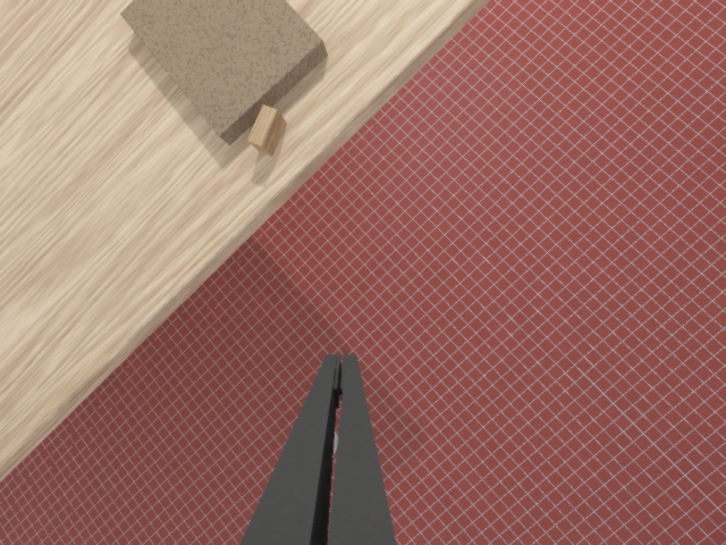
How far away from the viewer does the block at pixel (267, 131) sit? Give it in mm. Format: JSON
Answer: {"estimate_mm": 338}
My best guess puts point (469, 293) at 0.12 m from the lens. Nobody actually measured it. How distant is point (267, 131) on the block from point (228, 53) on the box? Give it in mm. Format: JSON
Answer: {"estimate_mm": 111}
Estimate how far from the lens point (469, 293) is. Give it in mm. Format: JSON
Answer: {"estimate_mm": 1052}
